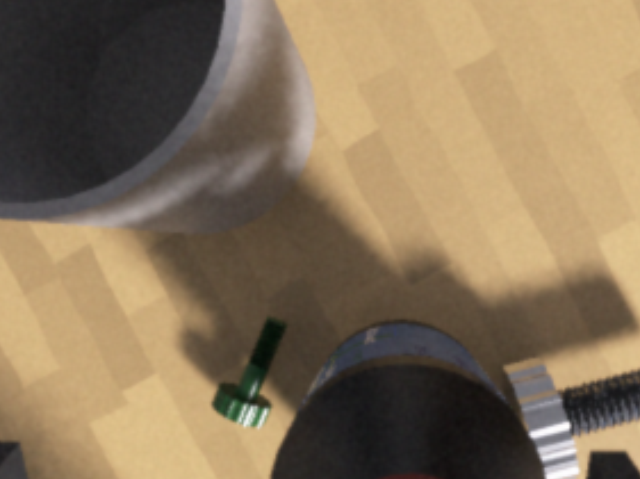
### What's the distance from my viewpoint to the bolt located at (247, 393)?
21.4 cm.

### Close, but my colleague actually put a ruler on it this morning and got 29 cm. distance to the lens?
29 cm.

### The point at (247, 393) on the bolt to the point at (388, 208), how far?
10.5 cm.

